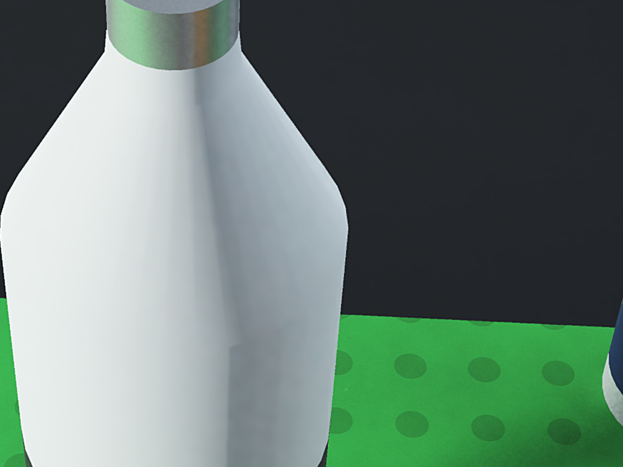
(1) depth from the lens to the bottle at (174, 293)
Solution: About 40.6 cm.
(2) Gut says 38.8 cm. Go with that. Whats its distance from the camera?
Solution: About 40.6 cm.
